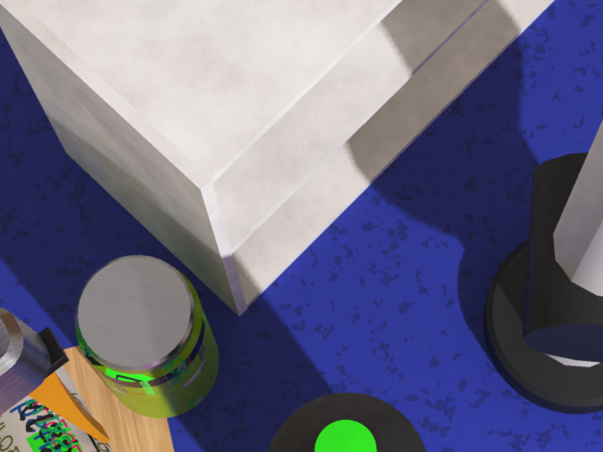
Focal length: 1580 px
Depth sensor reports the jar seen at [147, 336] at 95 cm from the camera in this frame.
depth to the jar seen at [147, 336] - 95 cm
